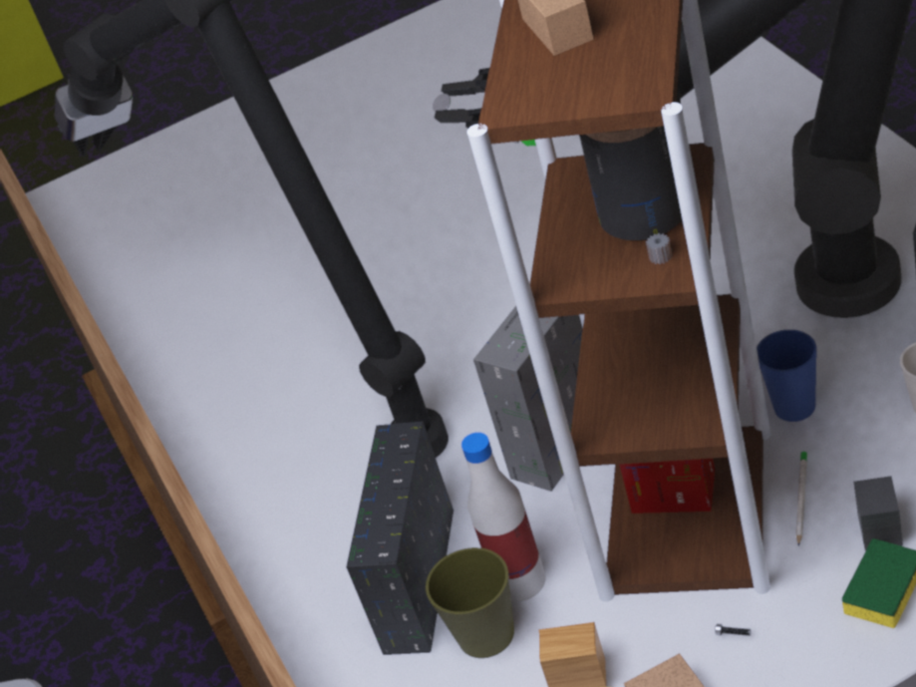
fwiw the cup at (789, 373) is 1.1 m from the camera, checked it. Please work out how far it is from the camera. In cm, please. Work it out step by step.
Depth ≈ 110.0 cm, as given
So the depth is 110.0 cm.
